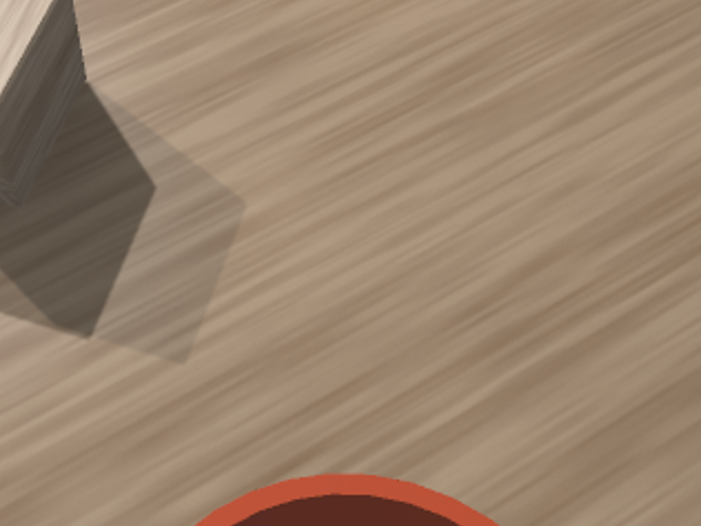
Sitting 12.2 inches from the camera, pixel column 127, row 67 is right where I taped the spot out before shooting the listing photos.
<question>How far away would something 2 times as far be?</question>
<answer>24.4 inches.</answer>
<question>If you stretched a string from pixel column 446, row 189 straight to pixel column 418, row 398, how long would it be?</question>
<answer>2.6 inches.</answer>
